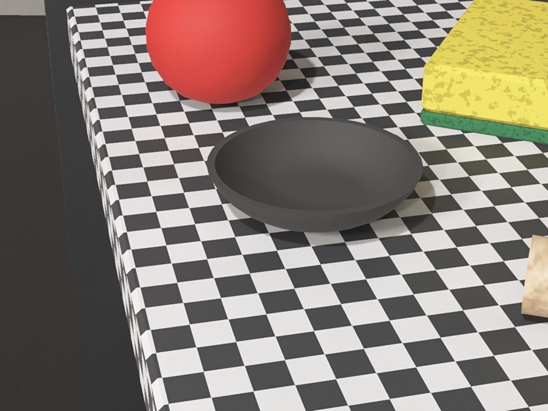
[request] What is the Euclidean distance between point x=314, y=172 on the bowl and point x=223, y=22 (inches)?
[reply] approx. 3.1 inches
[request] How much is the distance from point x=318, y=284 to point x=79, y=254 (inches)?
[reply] approx. 15.9 inches
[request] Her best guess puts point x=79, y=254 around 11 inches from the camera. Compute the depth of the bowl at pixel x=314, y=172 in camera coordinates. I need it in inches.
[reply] approx. 16.9 inches
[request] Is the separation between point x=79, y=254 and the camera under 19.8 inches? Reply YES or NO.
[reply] NO
